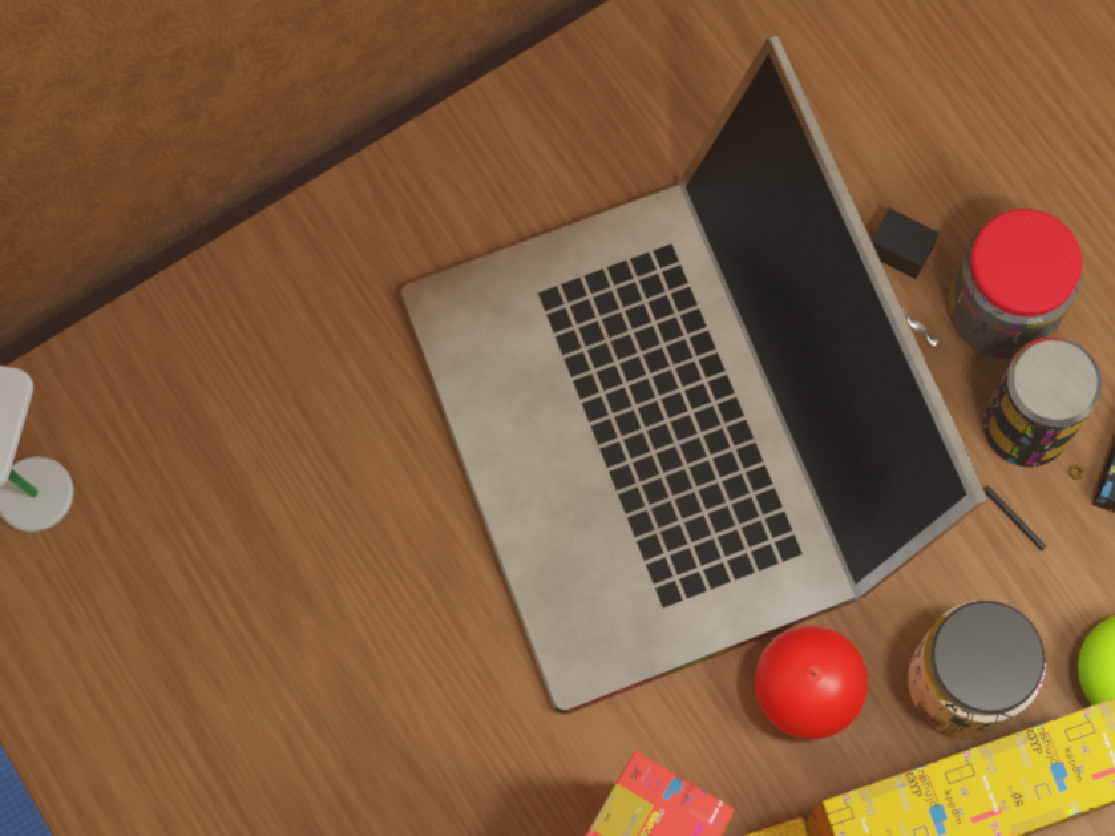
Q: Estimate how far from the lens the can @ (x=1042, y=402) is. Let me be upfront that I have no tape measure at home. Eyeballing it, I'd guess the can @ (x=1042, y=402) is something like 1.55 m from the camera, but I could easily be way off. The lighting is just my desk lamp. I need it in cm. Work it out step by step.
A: Actual size ≈ 6.3 cm
Edge pixels: (1002, 378), (1081, 425)
Size in the image = sqrt((1081 - 1002)^2 + (425 - 378)^2) = 92 px
Focal length ≈ 2050 px
Distance = focal length * actual size / size in the image = 2050 * 6.3 / 92 = 140.4 cm
